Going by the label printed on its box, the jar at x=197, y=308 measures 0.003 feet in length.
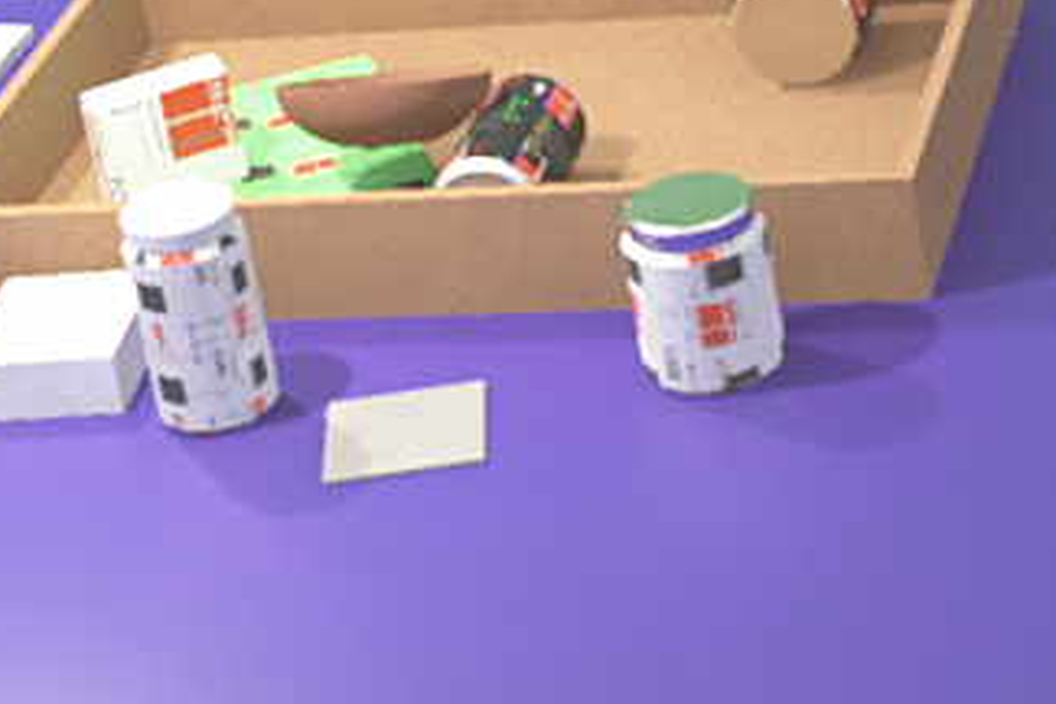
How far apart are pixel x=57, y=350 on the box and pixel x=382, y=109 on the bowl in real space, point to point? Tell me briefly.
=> Looks like 0.8 feet.
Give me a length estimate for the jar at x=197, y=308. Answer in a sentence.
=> It looks closer to 0.5 feet, so I'd double-check that 0.003 feet.
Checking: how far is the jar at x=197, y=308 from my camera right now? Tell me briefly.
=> Looks like 7.6 feet.
